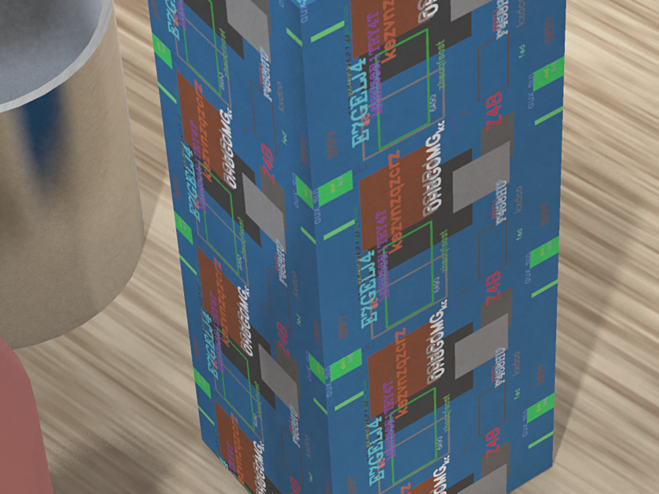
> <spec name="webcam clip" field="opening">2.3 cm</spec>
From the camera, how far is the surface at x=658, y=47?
Roughly 85.7 cm.
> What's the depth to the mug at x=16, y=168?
Close to 72.9 cm.
